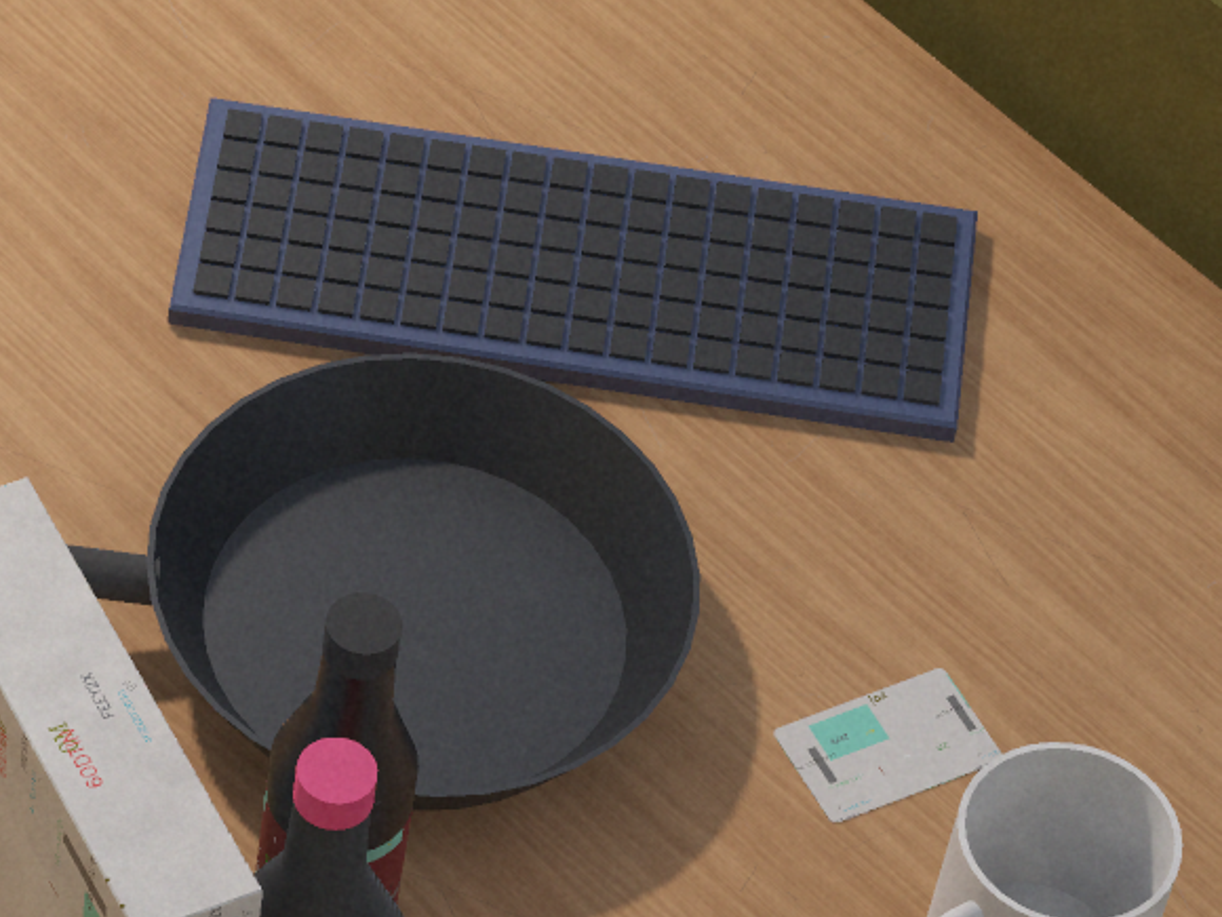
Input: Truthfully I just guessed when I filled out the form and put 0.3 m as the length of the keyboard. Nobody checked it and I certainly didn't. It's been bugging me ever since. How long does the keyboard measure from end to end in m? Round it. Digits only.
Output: 0.4
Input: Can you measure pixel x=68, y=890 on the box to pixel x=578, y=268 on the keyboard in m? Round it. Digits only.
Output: 0.6
